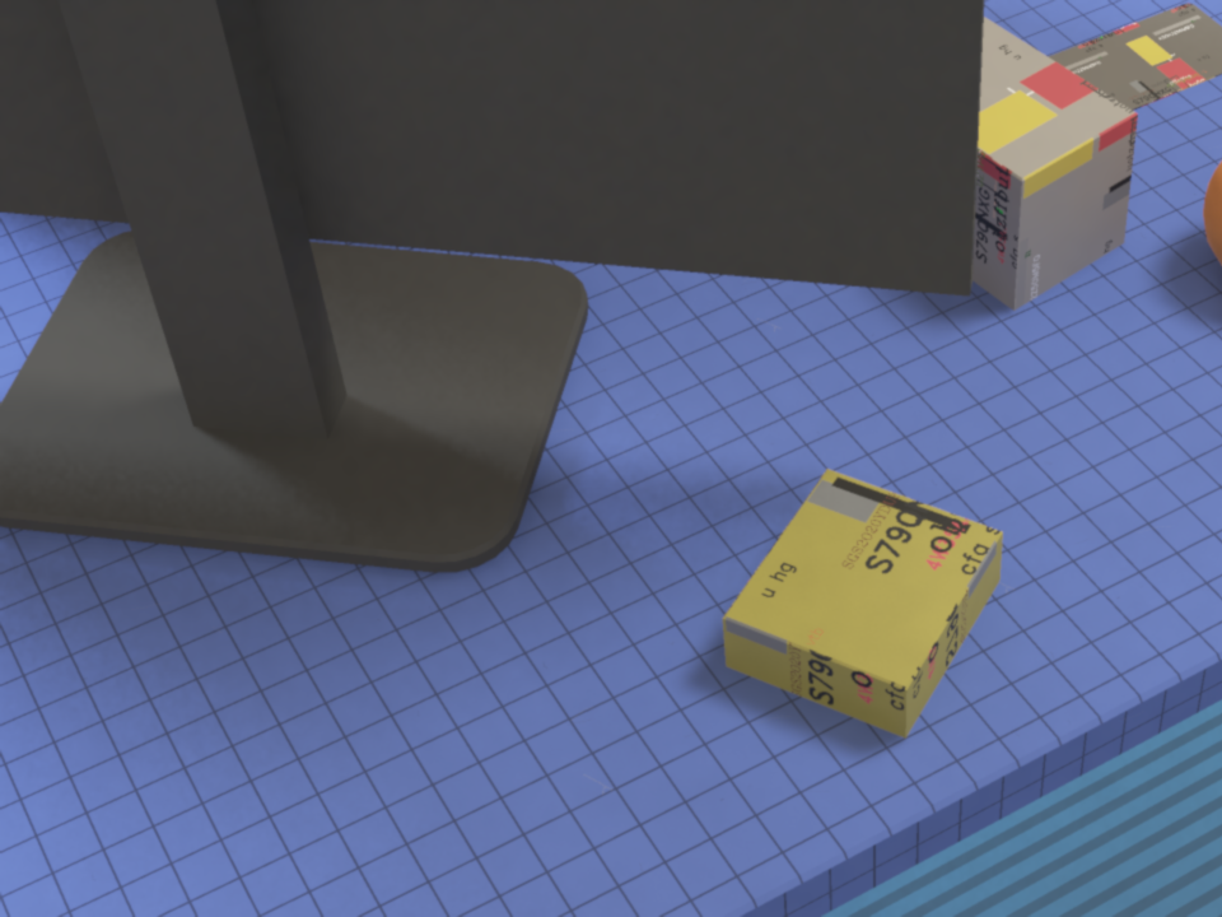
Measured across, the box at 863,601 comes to 7.7 cm.
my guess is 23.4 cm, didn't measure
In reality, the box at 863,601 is 7.7 cm wide.
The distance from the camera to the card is 103.5 cm.
